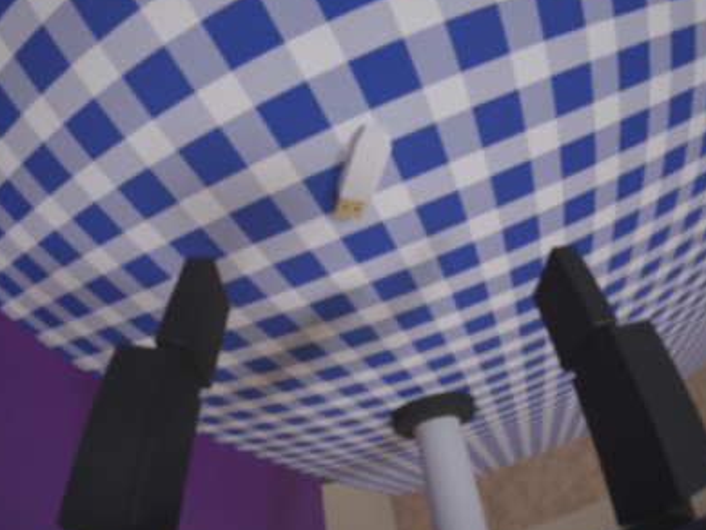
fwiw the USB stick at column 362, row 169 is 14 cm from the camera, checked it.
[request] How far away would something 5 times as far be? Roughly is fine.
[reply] 70 cm
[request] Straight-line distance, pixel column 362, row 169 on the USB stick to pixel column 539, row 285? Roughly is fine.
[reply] Approx. 8 cm
